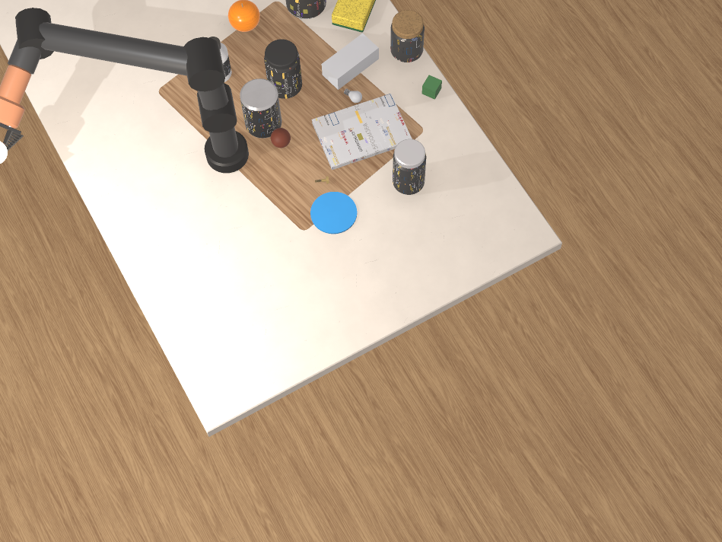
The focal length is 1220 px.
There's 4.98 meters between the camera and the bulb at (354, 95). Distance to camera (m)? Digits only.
4.98
